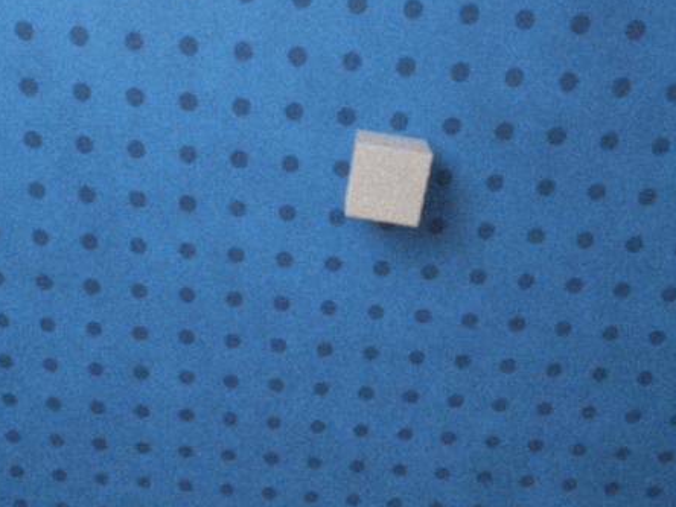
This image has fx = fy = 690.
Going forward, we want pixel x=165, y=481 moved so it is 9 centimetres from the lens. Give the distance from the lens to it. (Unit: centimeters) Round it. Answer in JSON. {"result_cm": 55}
